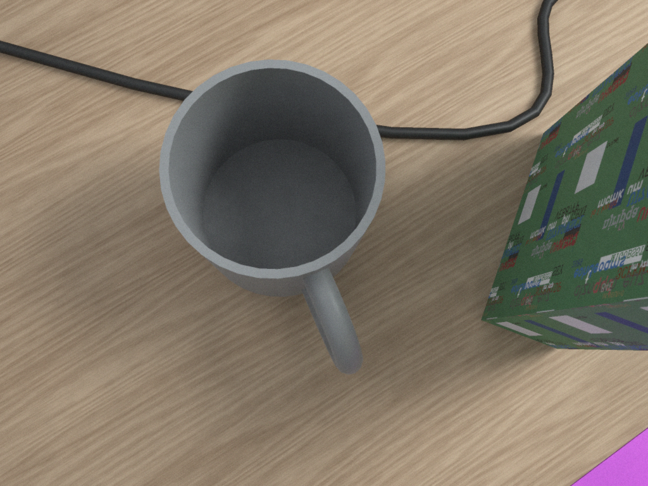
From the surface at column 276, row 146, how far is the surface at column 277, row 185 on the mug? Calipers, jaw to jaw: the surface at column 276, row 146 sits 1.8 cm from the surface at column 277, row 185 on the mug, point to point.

1.8 cm

